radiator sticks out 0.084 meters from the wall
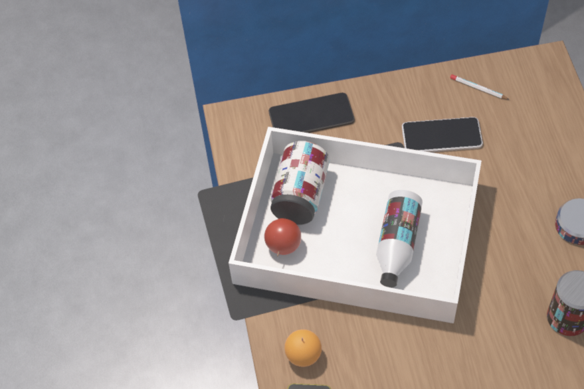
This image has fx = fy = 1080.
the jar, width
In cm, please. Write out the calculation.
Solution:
Distance from the camera ≈ 196.9 cm
Edges: (277, 176), (322, 188)
Span in the image = √((322 − 277)² + (188 − 176)²) = 47 px
Real span = distance from the camera × span in the image / focal length = 196.9 × 47 / 1080 = 8.6 cm
